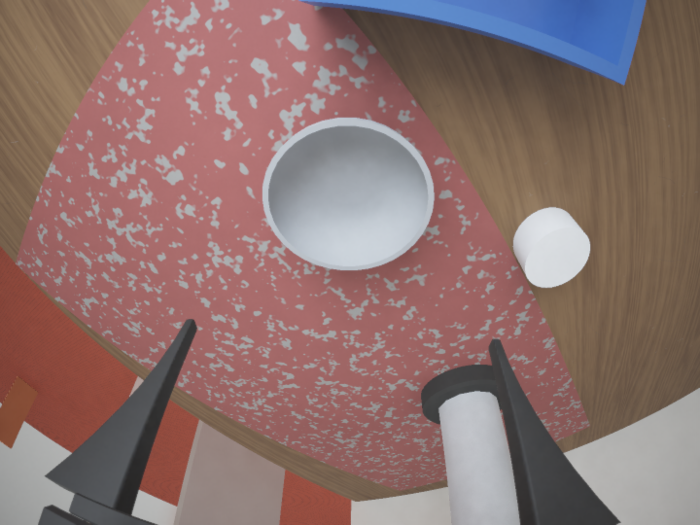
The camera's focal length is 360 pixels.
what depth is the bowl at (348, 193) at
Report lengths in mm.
200 mm.
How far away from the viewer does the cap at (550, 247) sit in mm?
196 mm.
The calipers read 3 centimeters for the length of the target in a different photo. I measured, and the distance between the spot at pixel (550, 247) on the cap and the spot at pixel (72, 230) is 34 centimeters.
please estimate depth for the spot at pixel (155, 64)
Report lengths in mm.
154 mm.
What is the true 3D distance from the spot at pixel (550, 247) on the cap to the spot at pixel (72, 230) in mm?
340 mm.
